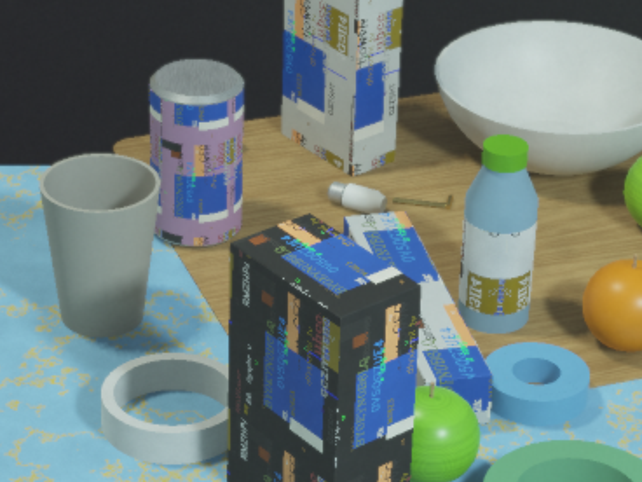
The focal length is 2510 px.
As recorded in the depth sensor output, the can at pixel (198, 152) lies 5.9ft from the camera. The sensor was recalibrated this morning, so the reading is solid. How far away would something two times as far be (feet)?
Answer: Going by the figure you gave, it's 11.8ft.
